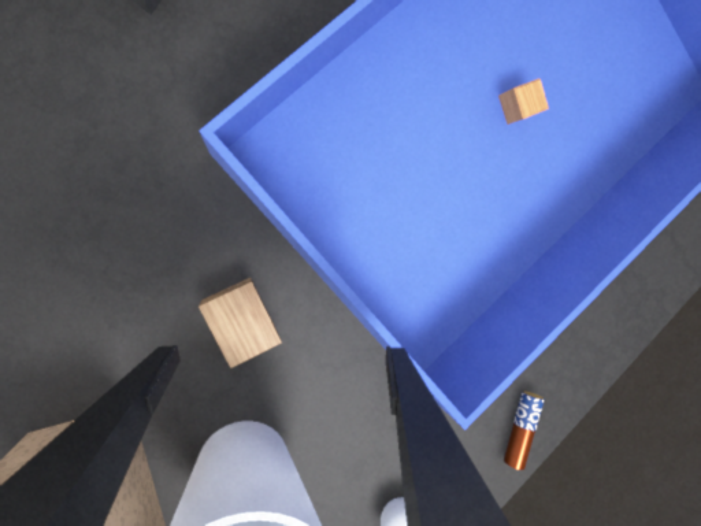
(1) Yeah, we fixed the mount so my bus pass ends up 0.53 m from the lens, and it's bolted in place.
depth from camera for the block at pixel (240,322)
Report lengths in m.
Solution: 0.237 m
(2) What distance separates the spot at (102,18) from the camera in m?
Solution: 0.224 m
